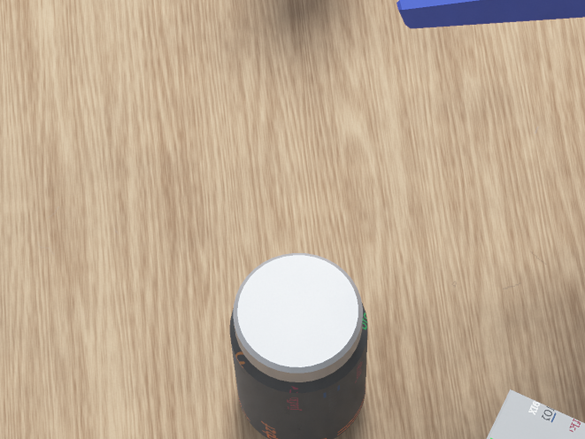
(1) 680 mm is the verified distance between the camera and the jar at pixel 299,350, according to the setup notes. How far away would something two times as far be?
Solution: 1360 mm.
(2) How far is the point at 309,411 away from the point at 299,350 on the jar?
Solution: Roughly 37 mm.
